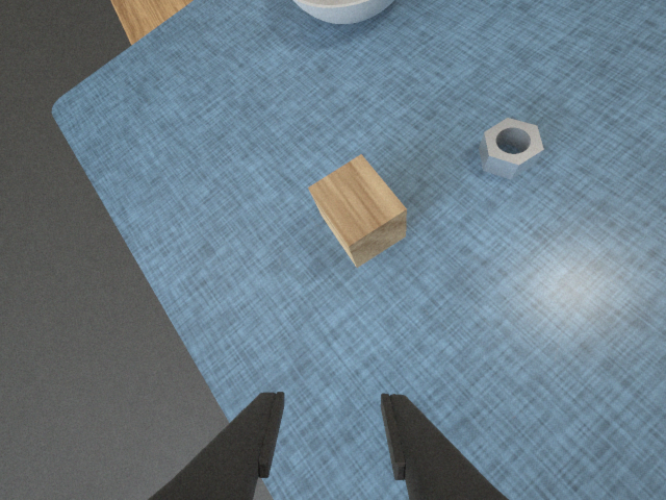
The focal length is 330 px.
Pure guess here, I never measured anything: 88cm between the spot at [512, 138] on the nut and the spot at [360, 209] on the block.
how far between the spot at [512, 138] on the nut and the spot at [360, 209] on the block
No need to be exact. 12cm
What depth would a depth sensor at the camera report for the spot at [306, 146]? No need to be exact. 26cm
